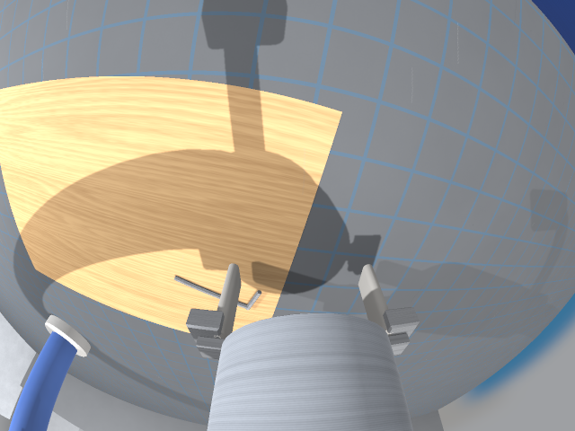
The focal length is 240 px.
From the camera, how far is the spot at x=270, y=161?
11.3 cm from the camera.

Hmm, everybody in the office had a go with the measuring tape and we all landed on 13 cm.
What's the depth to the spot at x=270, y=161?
Using the given value, 13 cm.

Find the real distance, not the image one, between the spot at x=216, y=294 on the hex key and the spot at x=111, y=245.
I get 10.1 cm.

